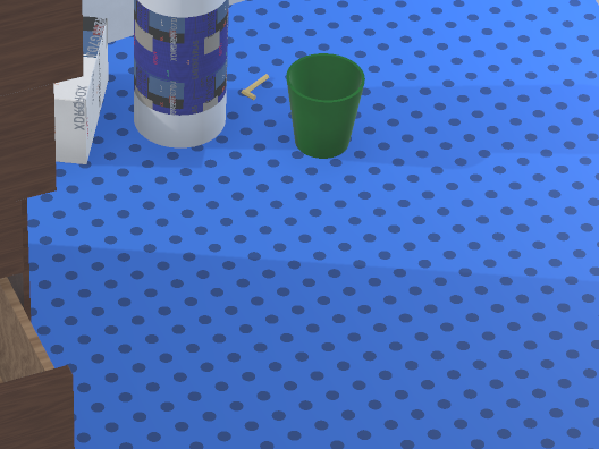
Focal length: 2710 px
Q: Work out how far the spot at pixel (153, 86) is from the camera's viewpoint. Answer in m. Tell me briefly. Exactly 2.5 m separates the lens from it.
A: 2.5 m from the camera.
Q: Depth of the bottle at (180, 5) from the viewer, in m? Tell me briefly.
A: The camera is 2.43 m from the bottle at (180, 5).
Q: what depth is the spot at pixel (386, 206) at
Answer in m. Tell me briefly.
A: The depth is 2.49 m.
